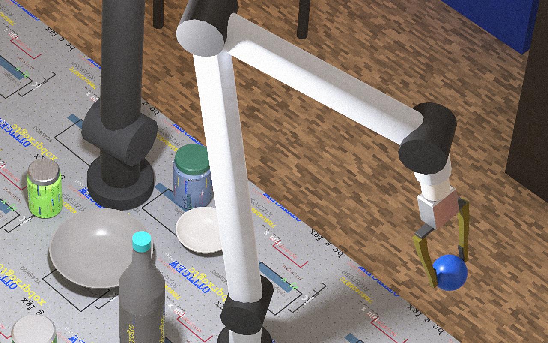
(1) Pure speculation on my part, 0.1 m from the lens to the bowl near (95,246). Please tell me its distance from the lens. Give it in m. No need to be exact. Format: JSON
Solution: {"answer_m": 3.5}
